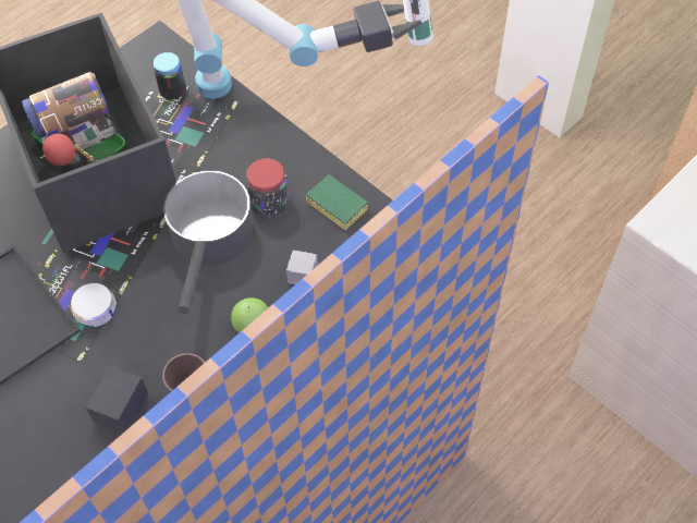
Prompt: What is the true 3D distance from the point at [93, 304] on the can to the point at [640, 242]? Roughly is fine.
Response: 1.2 m

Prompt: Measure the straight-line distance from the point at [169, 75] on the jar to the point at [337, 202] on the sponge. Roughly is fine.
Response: 0.5 m

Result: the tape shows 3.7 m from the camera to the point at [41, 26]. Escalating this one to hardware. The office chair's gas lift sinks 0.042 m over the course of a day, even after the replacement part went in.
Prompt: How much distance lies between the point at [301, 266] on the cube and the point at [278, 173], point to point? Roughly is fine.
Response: 0.2 m

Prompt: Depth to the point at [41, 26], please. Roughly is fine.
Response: 3.7 m

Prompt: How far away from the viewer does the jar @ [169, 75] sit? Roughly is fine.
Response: 2.2 m

